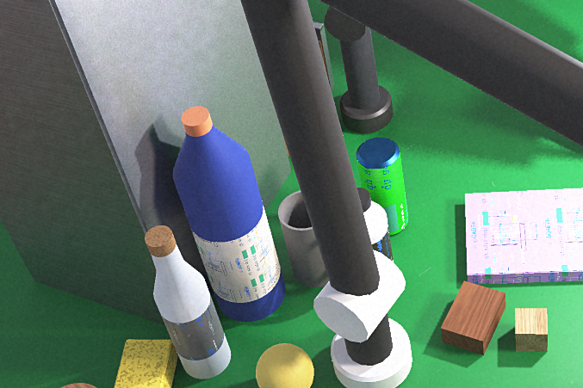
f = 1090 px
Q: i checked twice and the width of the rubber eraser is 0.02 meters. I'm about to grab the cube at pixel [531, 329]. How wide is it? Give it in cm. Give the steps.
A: Distance ≈ 122.7 cm
Edge pixels: (516, 329), (547, 329)
Span in the image = 547 − 516 = 31 px
True span = distance × span in the image / focal length = 122.7 × 31 / 1090 = 3.5 cm
